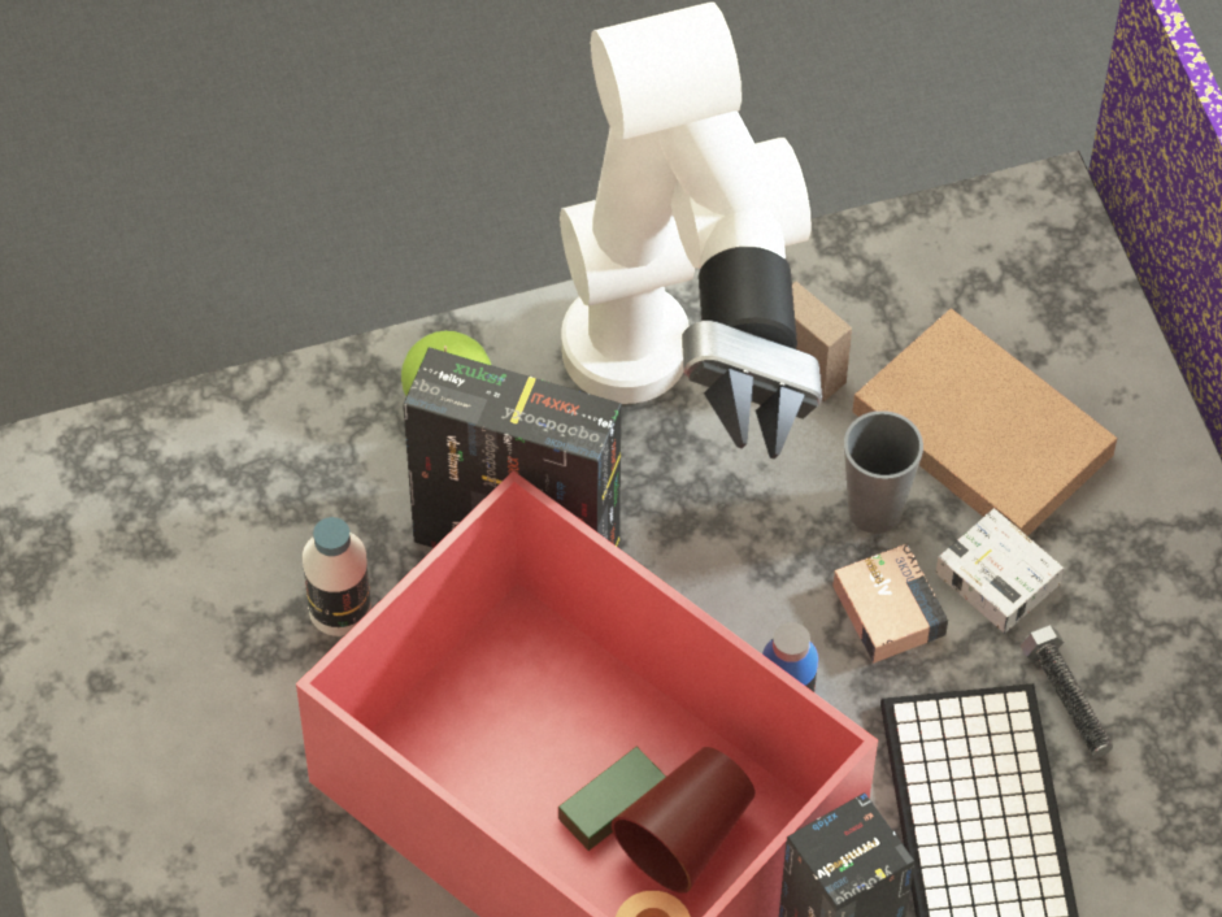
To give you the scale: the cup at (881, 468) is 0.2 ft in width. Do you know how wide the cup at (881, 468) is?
0.2 ft

